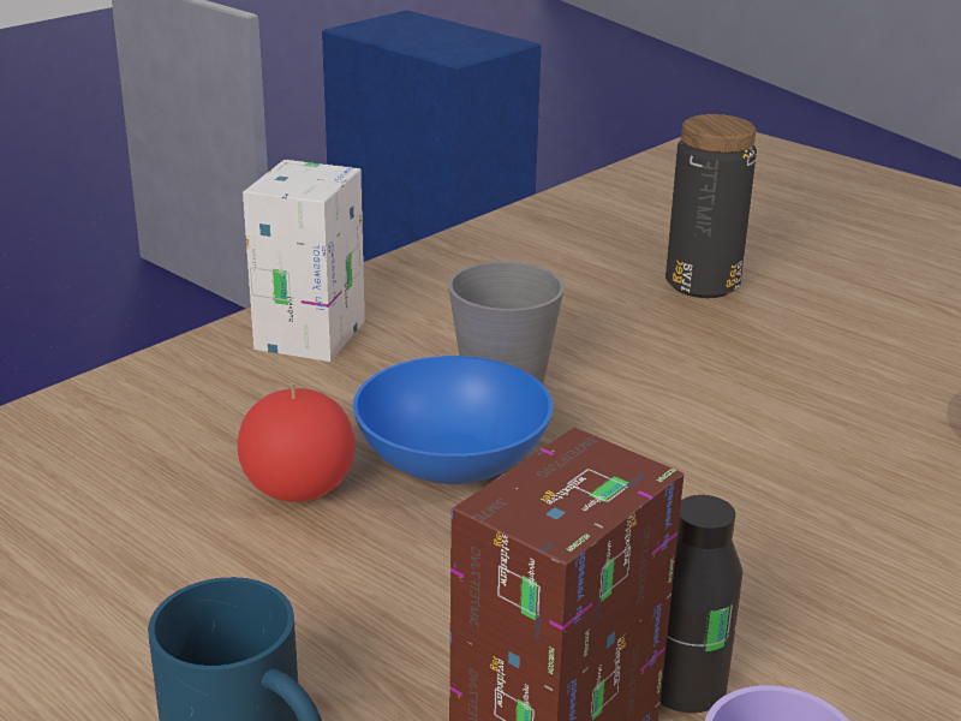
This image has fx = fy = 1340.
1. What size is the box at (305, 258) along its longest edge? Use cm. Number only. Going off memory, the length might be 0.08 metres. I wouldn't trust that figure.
15.5
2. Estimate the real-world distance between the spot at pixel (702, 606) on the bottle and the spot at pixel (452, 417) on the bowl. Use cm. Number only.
32.8
